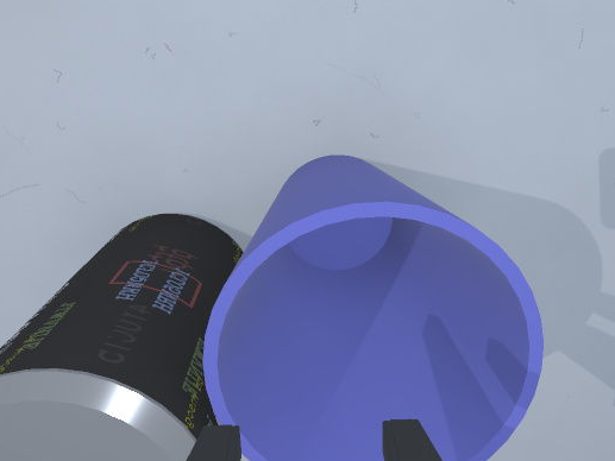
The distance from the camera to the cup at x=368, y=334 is 183 millimeters.
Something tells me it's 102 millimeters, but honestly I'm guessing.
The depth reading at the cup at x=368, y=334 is 183 millimeters.
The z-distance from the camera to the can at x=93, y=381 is 110 millimeters.
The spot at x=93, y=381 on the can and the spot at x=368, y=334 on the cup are 96 millimeters apart.
